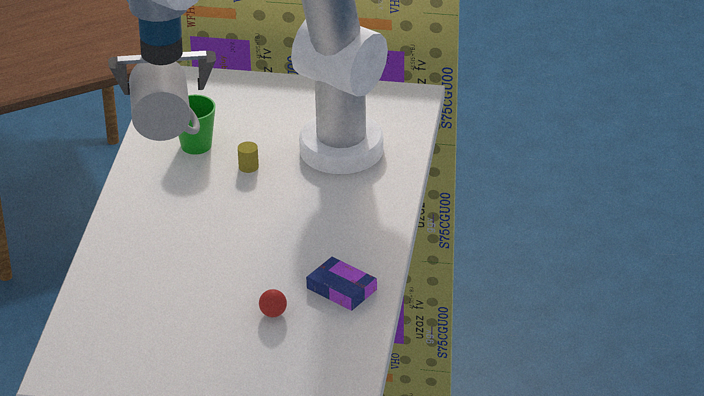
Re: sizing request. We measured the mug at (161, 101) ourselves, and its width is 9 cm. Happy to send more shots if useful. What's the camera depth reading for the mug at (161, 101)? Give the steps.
Actual span = 9.0 cm (as stated)
Edges: (131, 103), (188, 99)
Apparent span = sqrt((188 - 131)^2 + (103 - 99)^2) = 57 px
Focal length ≈ 2000 px
Distance from the camera = focal length * actual span / apparent span = 2000 * 9.0 / 57 = 315.8 cm
